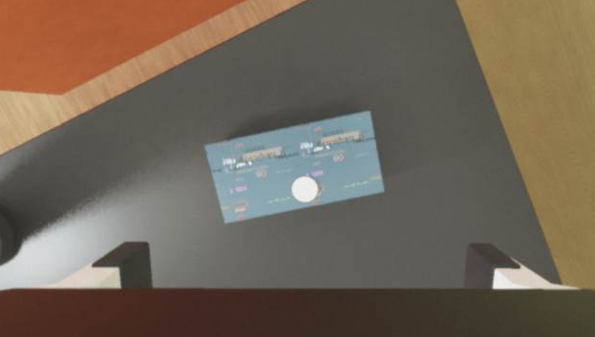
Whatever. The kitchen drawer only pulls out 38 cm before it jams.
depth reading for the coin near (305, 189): 35.9 cm
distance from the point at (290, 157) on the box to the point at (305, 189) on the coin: 3.6 cm
